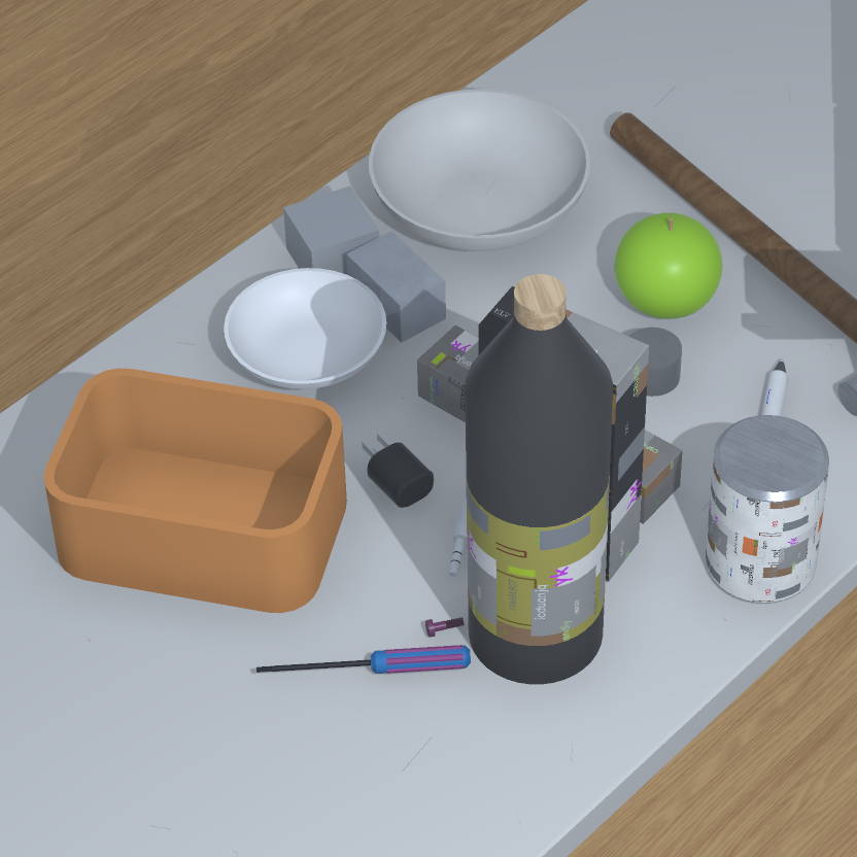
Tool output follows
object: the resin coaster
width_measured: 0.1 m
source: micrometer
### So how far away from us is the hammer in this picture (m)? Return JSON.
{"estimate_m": 2.03}

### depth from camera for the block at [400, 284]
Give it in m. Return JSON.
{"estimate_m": 2.01}

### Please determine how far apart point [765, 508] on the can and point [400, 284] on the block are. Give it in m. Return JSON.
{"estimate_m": 0.36}

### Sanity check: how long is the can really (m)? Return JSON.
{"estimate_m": 0.13}

